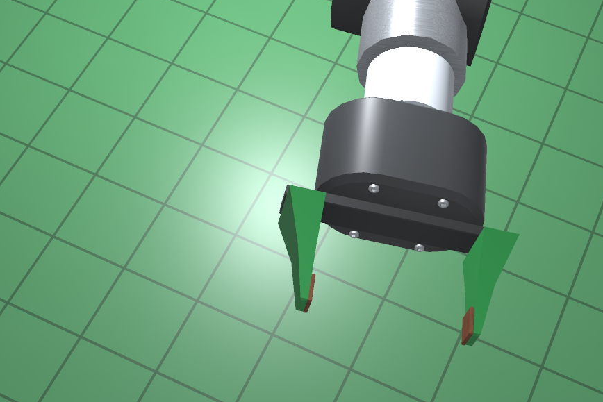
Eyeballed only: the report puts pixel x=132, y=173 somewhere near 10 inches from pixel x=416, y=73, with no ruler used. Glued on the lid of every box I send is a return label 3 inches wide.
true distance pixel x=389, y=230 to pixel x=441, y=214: 1 inch.
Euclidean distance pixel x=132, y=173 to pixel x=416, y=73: 9 inches.
